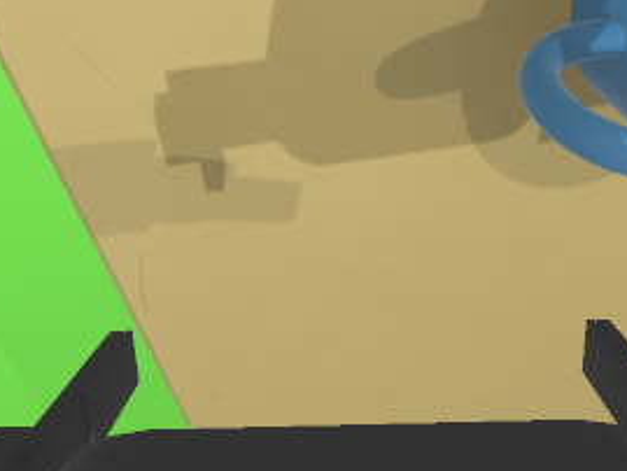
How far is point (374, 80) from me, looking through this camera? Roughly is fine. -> 22 cm
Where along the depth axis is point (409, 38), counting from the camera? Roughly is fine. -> 21 cm
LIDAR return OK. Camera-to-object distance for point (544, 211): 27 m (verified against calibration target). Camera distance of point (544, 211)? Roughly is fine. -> 27 m can't be right. It looks like about 27 cm.
